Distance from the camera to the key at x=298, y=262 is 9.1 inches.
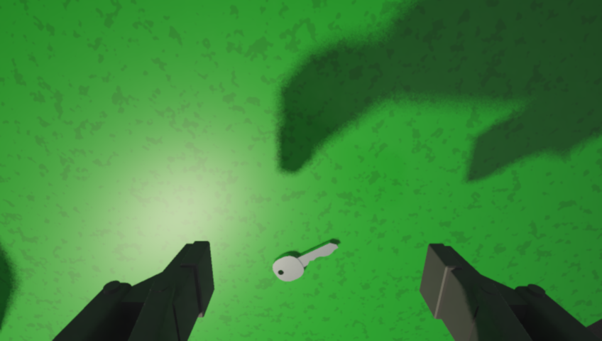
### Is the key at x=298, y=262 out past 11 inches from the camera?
no

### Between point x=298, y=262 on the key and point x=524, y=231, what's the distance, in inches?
~7.2 inches

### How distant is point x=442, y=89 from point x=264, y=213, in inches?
~6.1 inches

